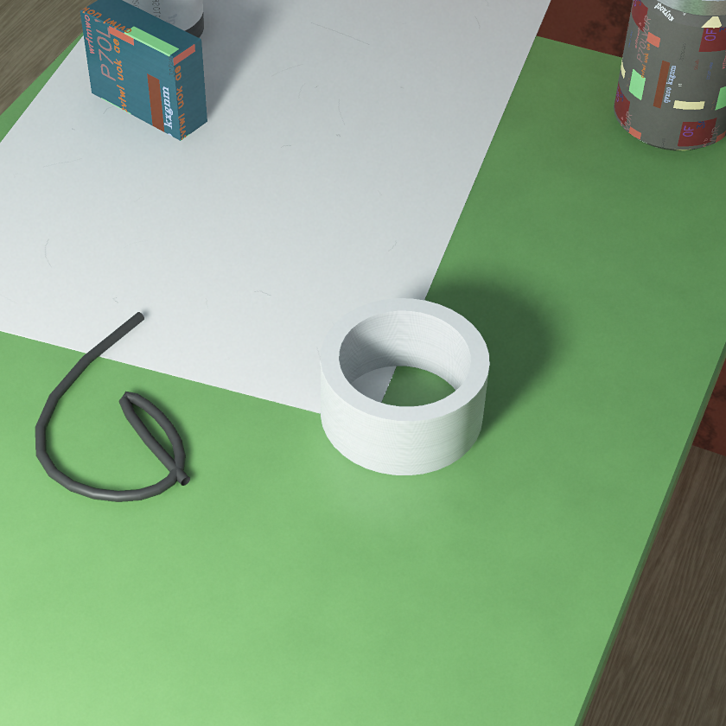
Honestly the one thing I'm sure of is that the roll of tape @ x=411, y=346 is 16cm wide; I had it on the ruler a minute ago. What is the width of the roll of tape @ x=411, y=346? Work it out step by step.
Real size = 16.0 cm (your figure)
So the width is 16.0 cm.
